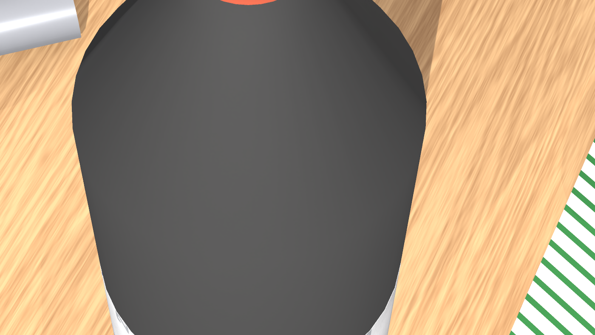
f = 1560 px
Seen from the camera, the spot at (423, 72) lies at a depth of 668 mm.
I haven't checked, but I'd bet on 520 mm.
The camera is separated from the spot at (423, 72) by 668 mm.
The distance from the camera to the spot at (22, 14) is 648 mm.
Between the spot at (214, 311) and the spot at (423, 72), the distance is 296 mm.
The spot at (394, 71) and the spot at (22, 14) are 312 mm apart.
